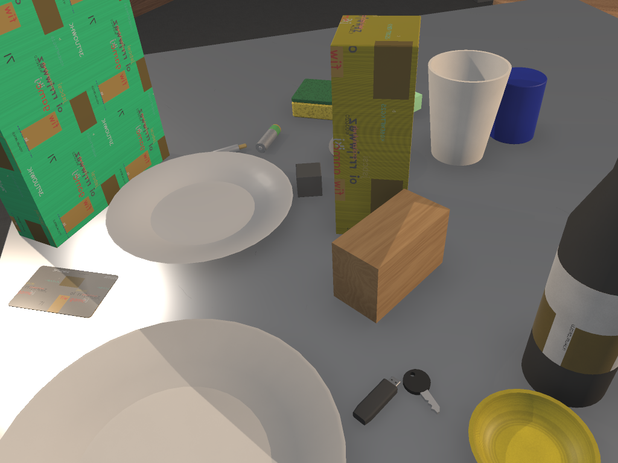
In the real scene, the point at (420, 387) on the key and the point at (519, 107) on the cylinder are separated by 0.382 m, point to point.
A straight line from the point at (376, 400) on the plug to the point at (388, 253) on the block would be 0.112 m long.
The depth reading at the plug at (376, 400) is 0.385 m.
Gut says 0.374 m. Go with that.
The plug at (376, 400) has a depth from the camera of 0.385 m.
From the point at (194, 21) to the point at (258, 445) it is 3.299 m.
